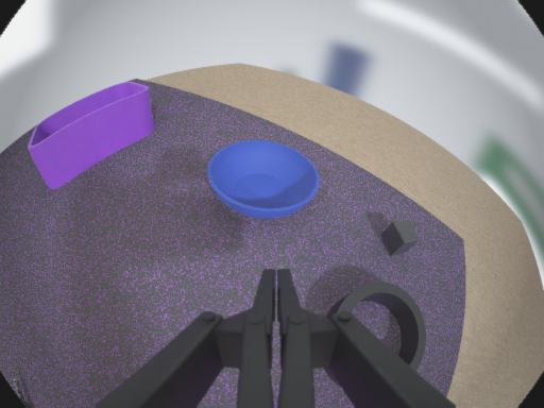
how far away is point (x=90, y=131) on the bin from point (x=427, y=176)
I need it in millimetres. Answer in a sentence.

The Euclidean distance from point (x=90, y=131) on the bin to point (x=427, y=176) measures 2637 millimeters.

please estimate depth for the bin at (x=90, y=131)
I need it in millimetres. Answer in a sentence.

The depth of the bin at (x=90, y=131) is 191 millimeters.

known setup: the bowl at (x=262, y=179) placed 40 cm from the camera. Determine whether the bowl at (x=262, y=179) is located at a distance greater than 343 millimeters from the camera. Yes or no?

Yes

